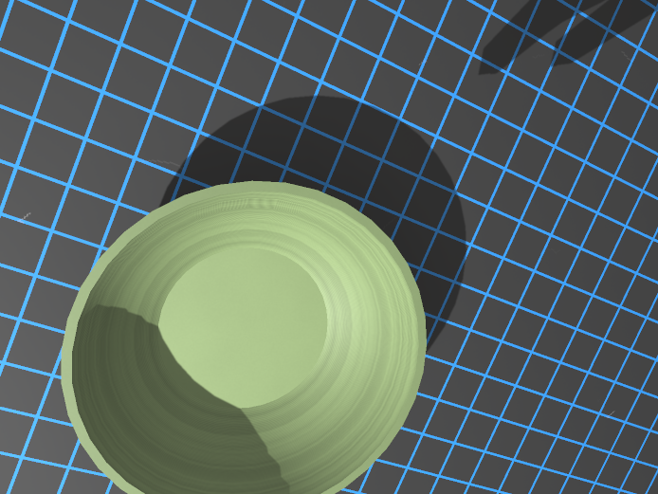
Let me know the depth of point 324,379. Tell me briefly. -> The camera is separated from point 324,379 by 231 millimeters.
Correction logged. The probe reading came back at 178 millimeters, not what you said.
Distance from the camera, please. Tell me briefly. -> The depth of point 324,379 is 178 millimeters.
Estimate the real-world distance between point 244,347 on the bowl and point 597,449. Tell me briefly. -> The direct distance between point 244,347 on the bowl and point 597,449 works out to 139 millimeters.
